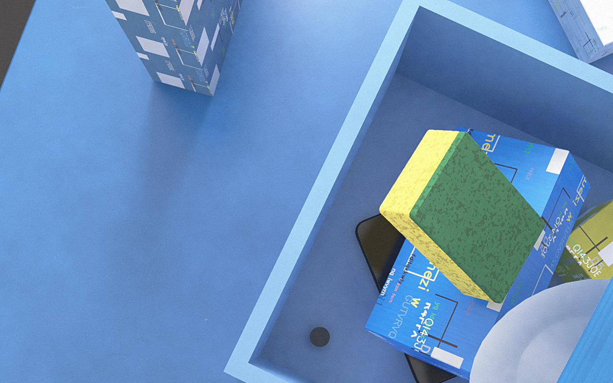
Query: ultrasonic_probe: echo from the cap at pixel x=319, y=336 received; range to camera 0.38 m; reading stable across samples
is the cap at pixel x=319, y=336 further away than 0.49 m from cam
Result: No
